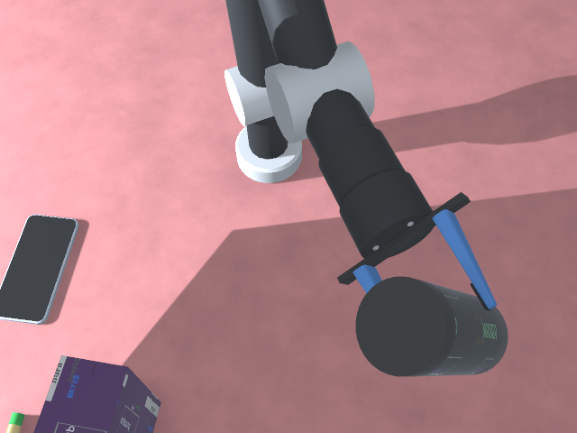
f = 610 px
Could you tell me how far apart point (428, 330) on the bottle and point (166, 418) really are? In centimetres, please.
45.5 cm
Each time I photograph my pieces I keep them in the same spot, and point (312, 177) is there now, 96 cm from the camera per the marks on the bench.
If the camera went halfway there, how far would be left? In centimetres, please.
48 cm
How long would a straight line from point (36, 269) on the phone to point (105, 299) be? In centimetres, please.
11.4 cm
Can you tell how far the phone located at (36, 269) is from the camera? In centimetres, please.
88.1 cm
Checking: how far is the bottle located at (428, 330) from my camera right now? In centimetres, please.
39.7 cm
